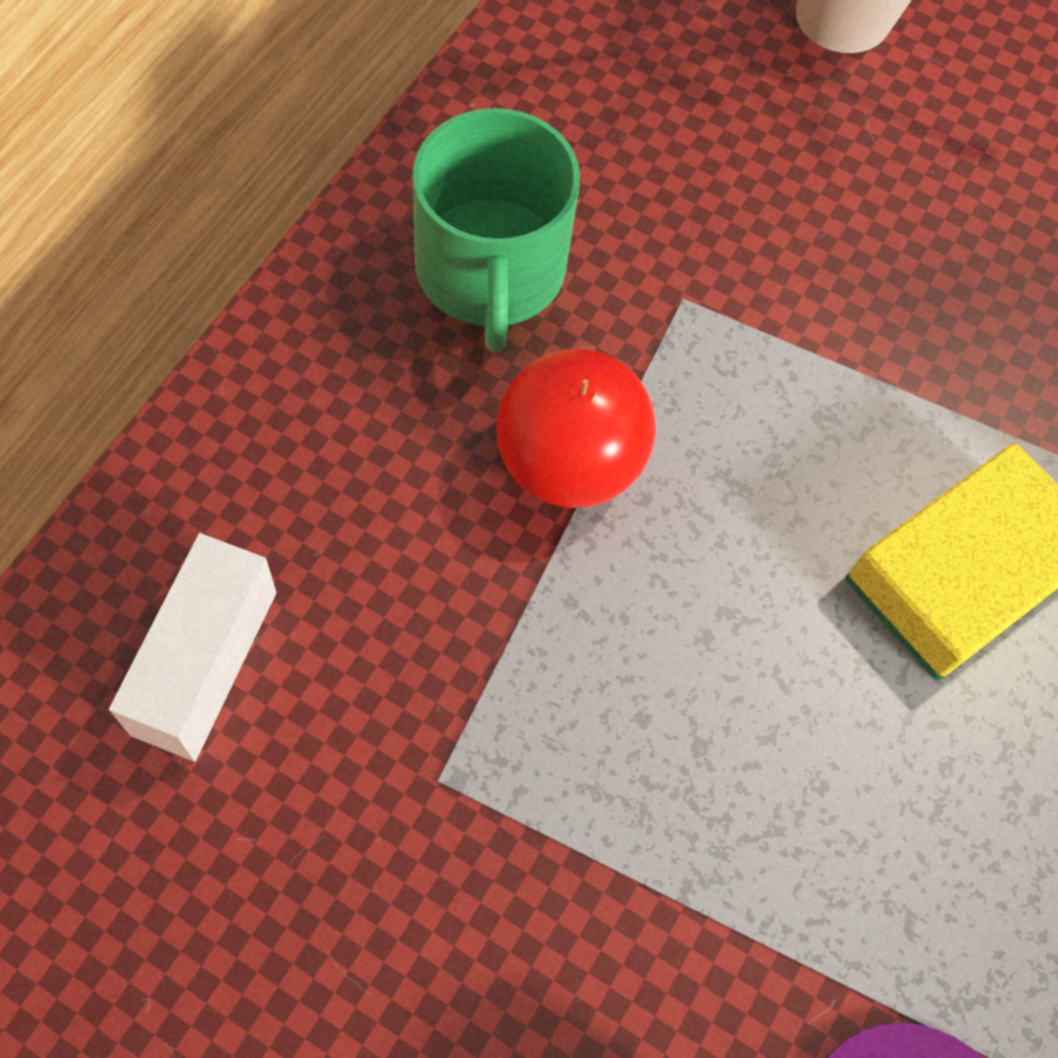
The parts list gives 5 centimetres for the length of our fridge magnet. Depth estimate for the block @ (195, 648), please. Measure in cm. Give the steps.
Physical size ≈ 9.7 cm
Endpoints: (149, 742), (241, 549)
Apparent size = √((241 - 149)² + (742 - 549)²) = 214 px
Focal length ≈ 1330 px
Distance = focal length · physical size / apparent size = 1330 · 9.7 / 214 = 60.3 cm
